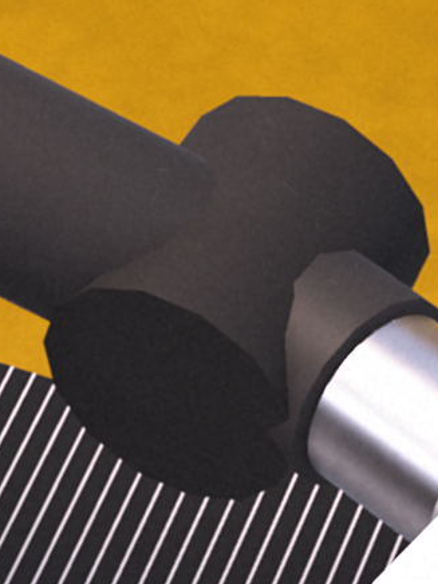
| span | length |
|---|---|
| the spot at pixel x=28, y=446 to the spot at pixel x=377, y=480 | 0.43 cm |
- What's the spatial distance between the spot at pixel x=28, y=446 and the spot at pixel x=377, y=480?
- 0.43 cm can't be right. It looks like about 0.43 meters.
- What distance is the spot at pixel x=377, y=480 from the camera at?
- About 1.32 meters.
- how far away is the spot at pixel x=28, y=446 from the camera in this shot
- About 1.72 meters from the camera.
